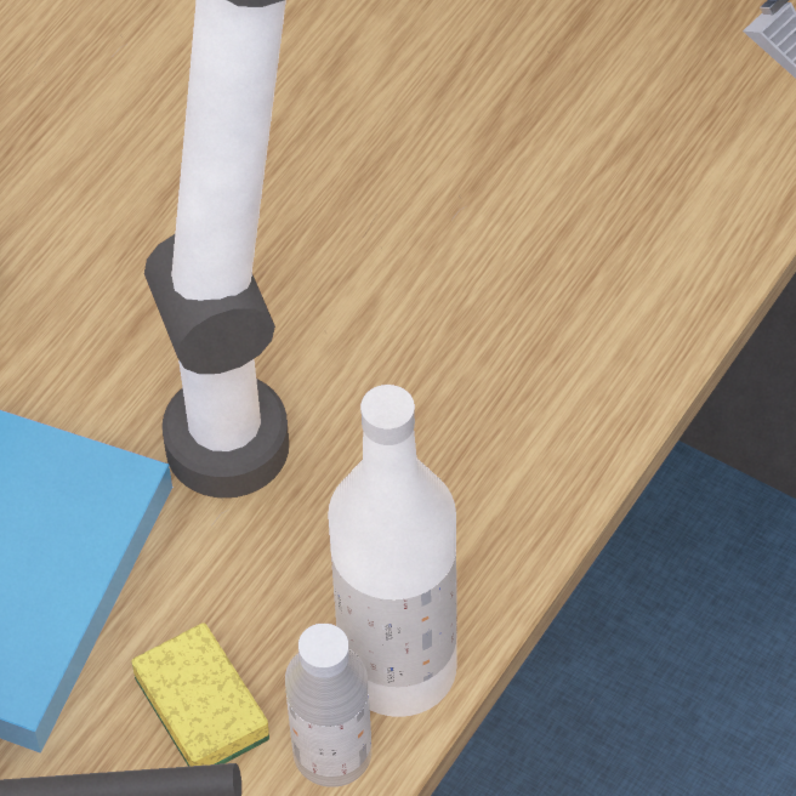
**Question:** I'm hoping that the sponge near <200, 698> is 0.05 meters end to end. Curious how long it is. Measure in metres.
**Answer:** I make the sponge near <200, 698> about 0.09 meters.

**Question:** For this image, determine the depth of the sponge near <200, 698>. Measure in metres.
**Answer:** The camera is 1.76 meters from the sponge near <200, 698>.

